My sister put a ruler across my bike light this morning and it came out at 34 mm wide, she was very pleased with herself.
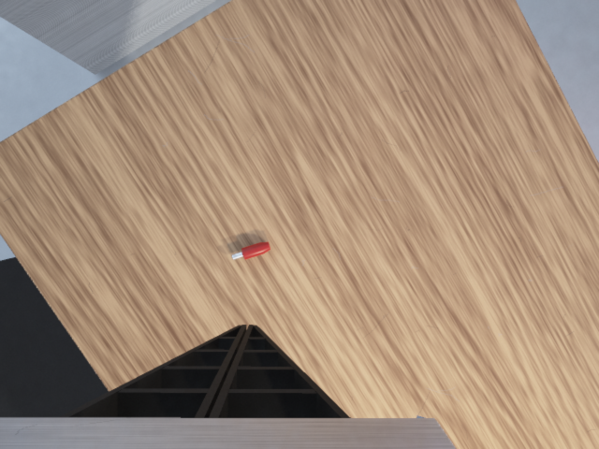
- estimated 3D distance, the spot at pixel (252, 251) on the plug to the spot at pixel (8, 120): 929 mm
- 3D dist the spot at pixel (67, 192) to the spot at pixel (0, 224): 67 mm
